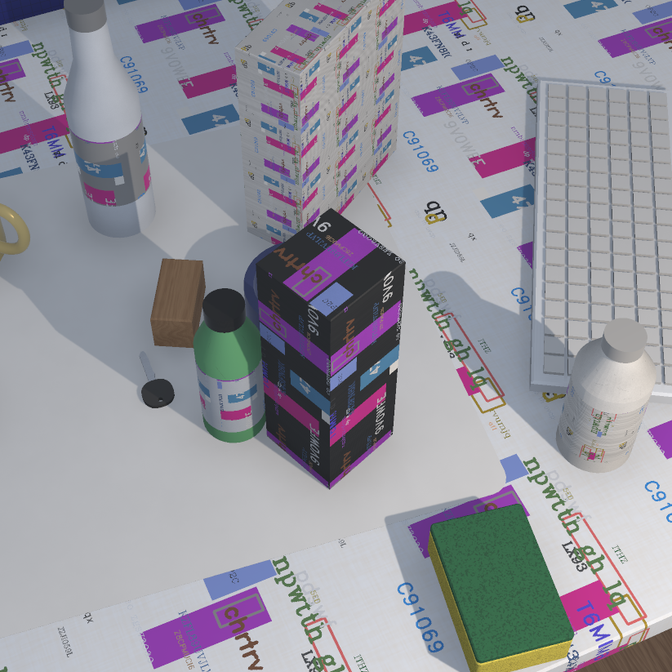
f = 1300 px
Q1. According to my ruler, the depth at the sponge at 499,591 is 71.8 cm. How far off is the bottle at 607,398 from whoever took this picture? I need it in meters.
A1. 0.738 metres

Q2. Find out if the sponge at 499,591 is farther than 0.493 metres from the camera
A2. yep

